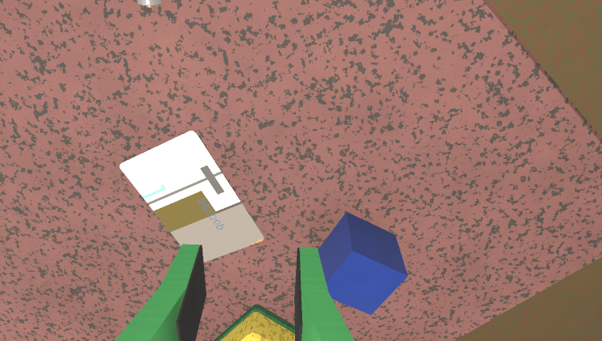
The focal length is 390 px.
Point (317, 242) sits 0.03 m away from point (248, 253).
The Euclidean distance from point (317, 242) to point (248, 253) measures 0.03 m.
